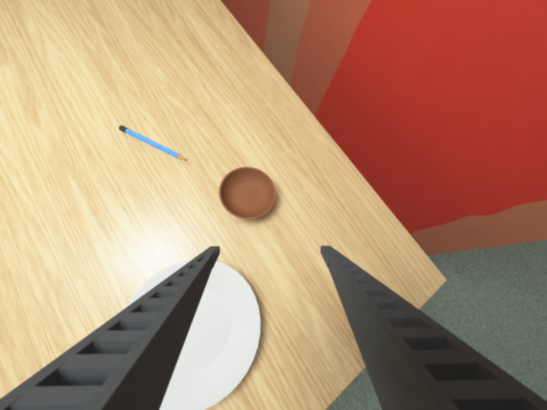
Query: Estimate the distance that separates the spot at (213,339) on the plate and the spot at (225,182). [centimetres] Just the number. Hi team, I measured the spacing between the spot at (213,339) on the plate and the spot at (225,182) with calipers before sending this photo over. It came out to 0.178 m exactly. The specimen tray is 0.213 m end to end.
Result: 17.8
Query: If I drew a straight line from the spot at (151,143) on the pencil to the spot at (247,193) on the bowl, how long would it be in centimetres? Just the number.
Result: 14.3
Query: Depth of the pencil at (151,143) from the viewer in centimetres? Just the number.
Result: 28.4
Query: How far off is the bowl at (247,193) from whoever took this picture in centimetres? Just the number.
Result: 28.8
